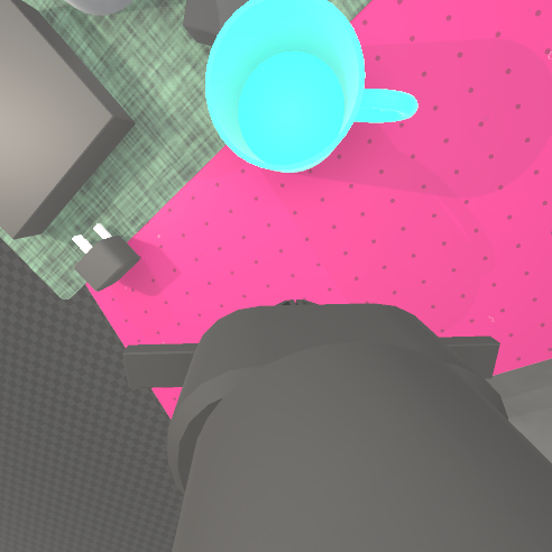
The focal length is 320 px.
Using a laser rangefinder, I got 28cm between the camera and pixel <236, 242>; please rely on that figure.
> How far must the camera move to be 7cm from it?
That comes to 21cm.
